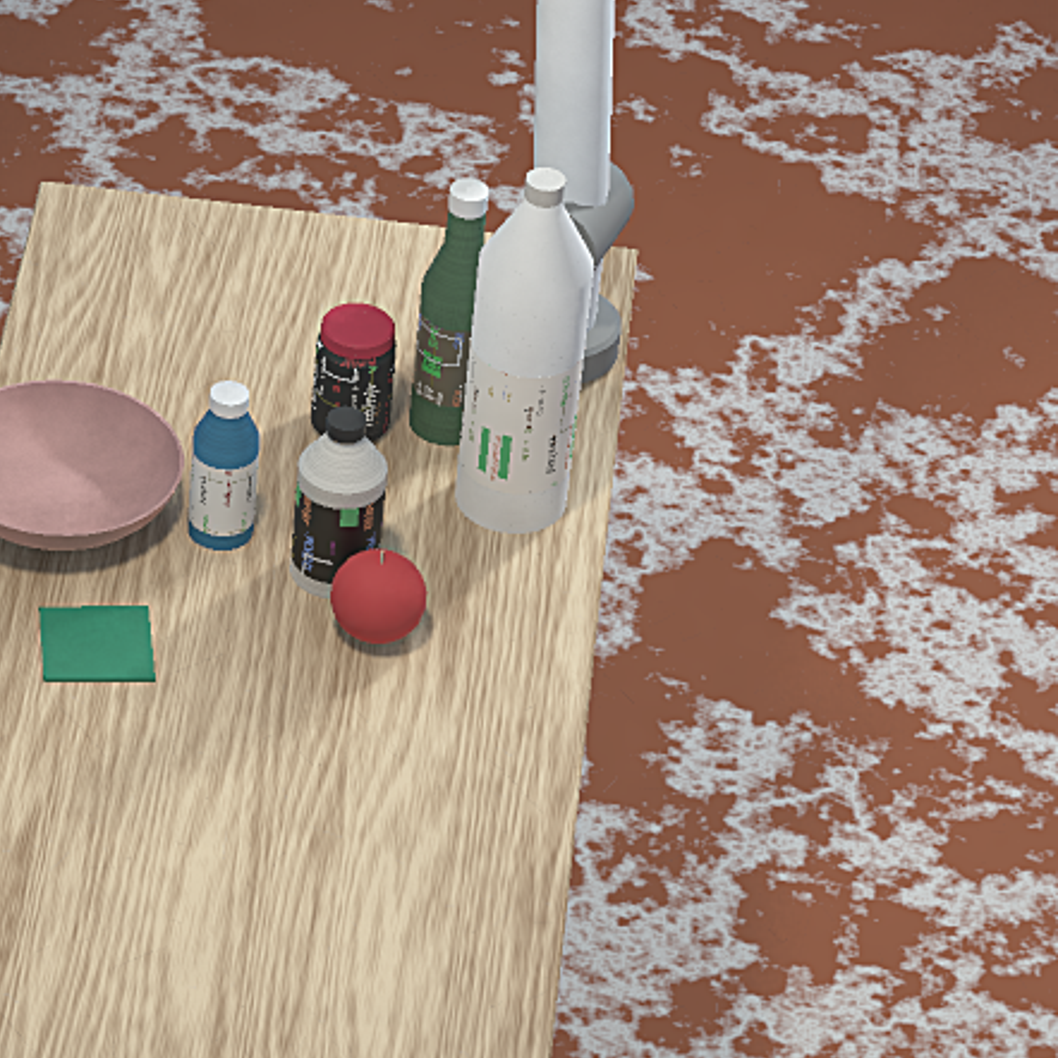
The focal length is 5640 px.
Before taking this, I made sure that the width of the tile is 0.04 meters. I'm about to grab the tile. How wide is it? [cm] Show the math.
Physical size ≈ 4.0 cm (given)
Answer: 4.0 cm
